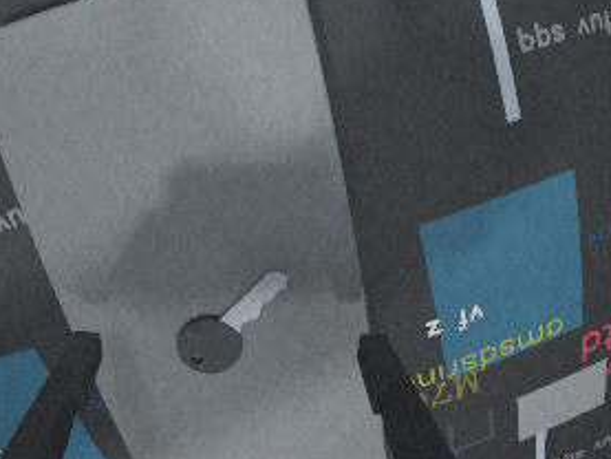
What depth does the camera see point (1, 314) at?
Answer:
About 19.8 cm
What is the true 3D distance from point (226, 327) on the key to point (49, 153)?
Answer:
About 7.6 cm
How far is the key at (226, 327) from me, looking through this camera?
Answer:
About 17.7 cm
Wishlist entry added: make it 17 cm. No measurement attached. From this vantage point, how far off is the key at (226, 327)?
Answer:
About 17.7 cm
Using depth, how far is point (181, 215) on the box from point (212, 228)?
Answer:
About 1 cm
